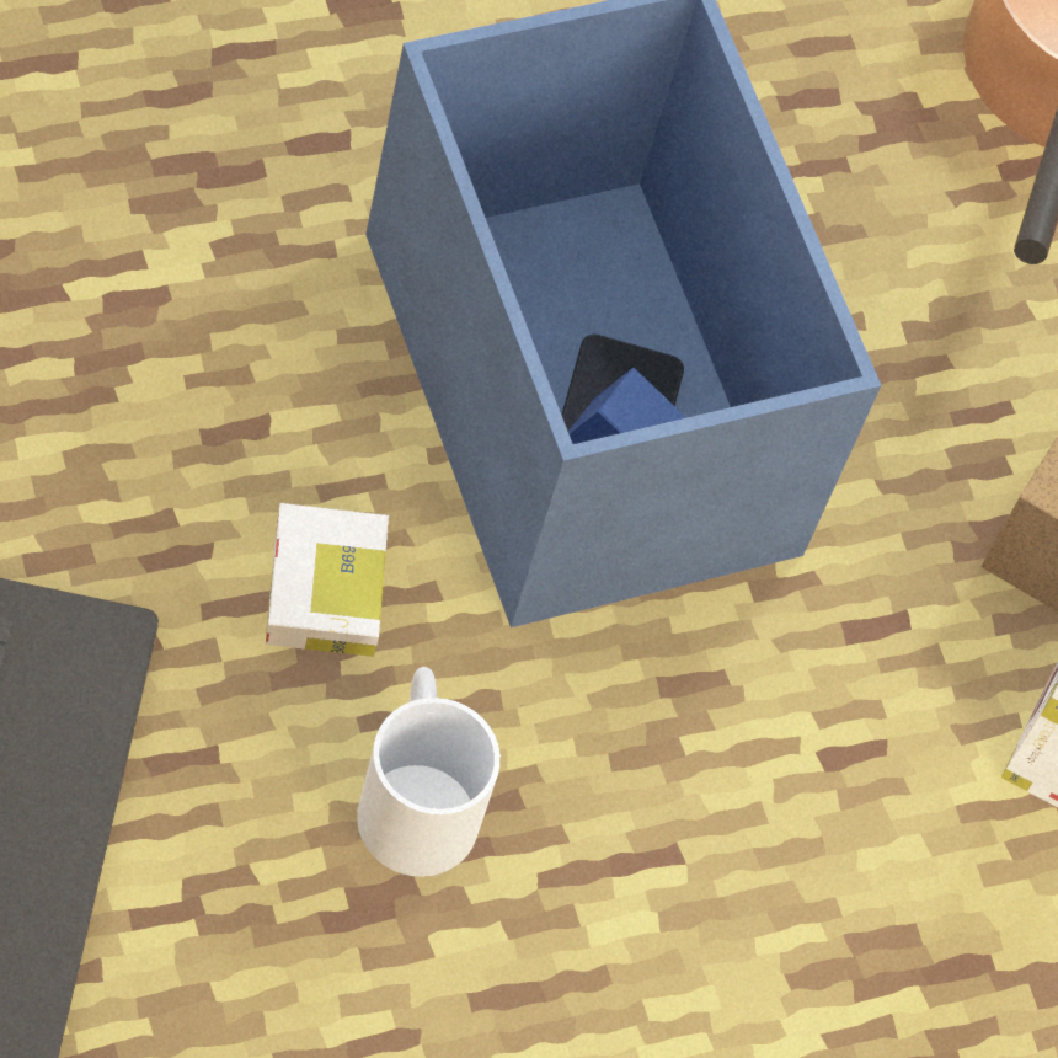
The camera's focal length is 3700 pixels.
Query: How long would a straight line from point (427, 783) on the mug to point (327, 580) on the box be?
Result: 0.14 m
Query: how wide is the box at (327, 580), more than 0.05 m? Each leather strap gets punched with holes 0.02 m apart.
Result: Yes
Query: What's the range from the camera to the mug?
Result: 2.27 m
